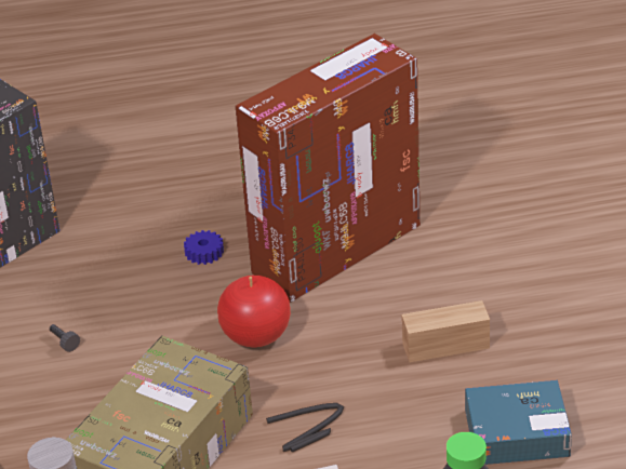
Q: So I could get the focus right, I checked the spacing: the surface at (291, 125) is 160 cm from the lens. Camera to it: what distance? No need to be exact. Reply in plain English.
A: You said it's 160 cm.
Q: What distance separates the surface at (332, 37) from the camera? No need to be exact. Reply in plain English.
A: That's 206 cm.
